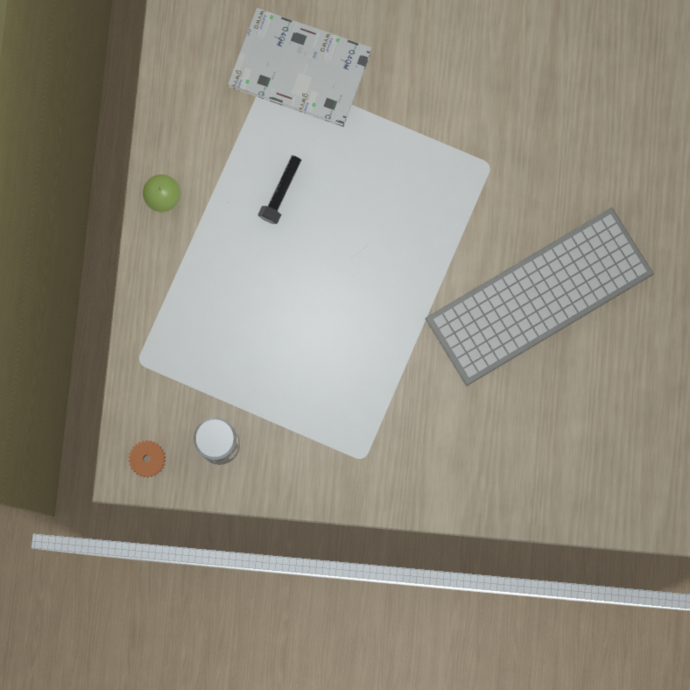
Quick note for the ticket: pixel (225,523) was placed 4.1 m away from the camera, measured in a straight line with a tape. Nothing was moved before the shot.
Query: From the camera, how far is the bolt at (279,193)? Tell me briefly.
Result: The bolt at (279,193) sits 3.26 m from the camera.
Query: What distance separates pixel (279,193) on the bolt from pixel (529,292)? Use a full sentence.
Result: Going straight from pixel (279,193) on the bolt to pixel (529,292) covers 0.52 m.
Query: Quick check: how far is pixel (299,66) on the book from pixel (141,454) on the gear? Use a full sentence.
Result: As the crow flies, pixel (299,66) on the book to pixel (141,454) on the gear is 0.81 m.
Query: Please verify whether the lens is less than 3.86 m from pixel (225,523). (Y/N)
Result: N.
